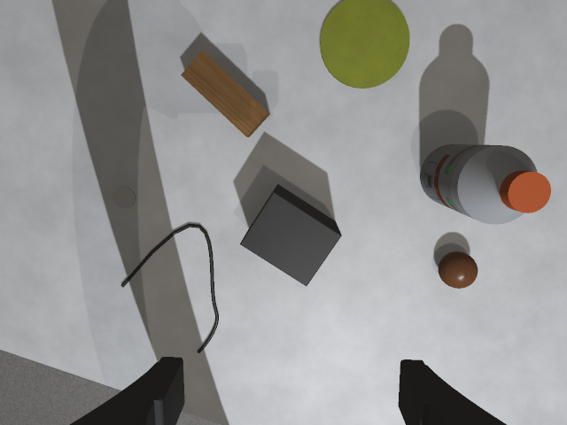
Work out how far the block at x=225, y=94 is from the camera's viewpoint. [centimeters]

About 42.7 centimeters

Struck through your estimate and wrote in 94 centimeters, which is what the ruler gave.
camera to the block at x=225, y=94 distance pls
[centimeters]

94 centimeters

